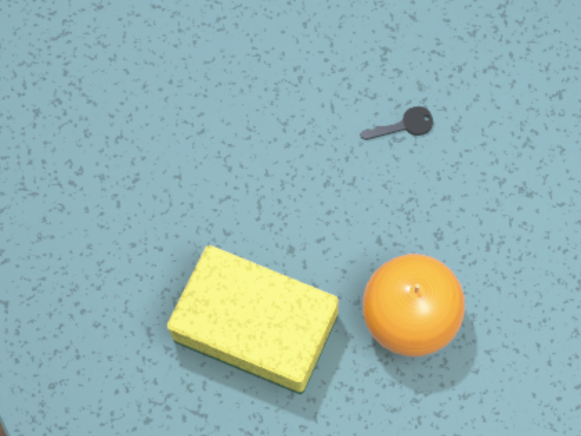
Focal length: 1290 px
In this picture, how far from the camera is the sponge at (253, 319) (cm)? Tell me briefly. Roughly 78.5 centimeters from the viewpoint.
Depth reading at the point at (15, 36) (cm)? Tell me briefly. About 89.8 centimeters.
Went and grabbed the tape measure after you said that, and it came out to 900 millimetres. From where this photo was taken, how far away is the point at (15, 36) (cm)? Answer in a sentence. The stated value is 90 centimeters.
